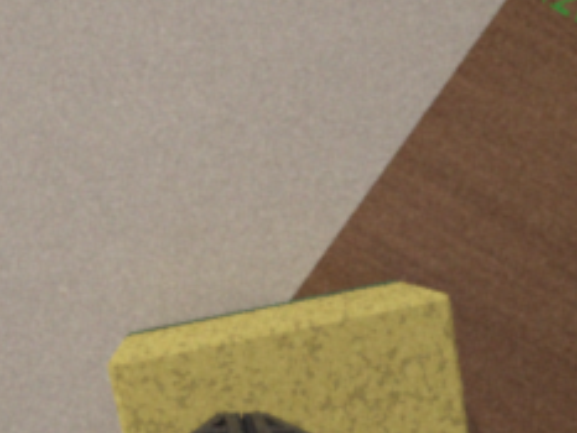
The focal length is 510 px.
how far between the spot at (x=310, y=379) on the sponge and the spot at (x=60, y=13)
14.1 cm
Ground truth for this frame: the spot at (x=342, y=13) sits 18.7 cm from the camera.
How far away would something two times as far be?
37.4 cm
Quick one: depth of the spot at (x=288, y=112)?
18.2 cm
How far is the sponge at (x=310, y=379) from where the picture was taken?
14.2 cm
